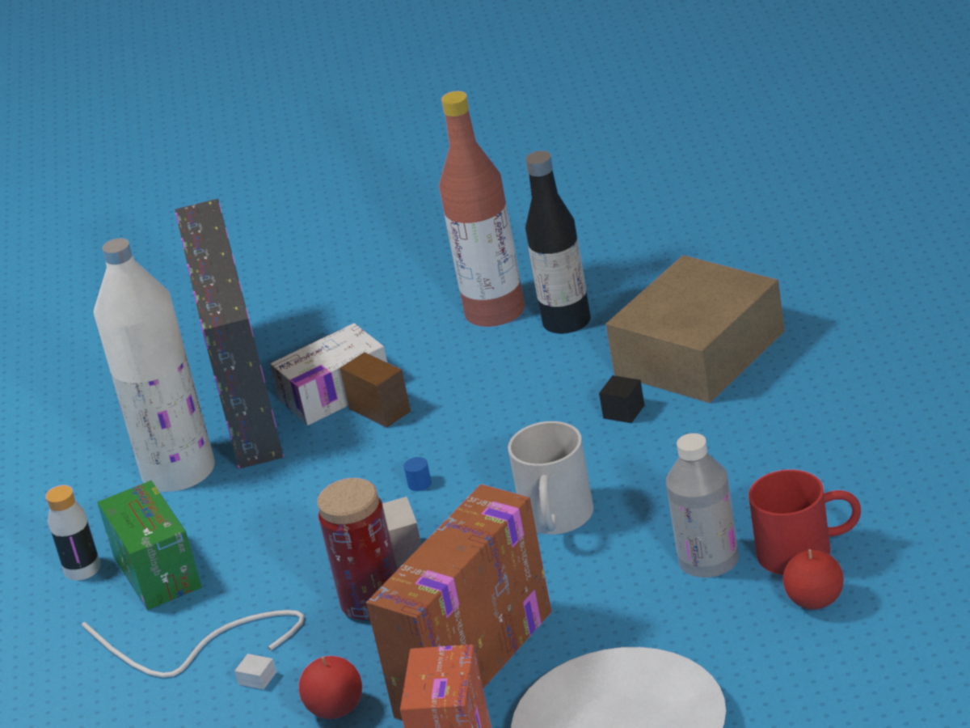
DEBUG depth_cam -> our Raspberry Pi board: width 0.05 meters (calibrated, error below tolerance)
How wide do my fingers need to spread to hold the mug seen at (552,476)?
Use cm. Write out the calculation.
Distance from the camera ≈ 294.9 cm
Opposite edges: (514, 484), (586, 471)
Apparent size = √((586 − 514)² + (484 − 471)²) = 73 px
Focal length ≈ 2720 px
Real size = distance from the camera × apparent size / focal length = 294.9 × 73 / 2720 = 7.9 cm
